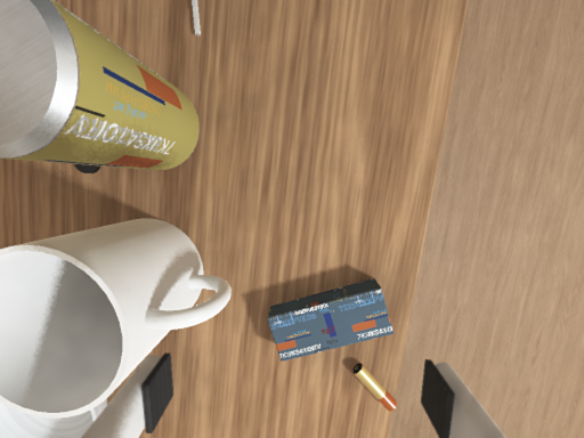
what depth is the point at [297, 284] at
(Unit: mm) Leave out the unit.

230

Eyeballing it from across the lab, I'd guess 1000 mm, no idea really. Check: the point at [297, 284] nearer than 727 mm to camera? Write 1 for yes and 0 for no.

1

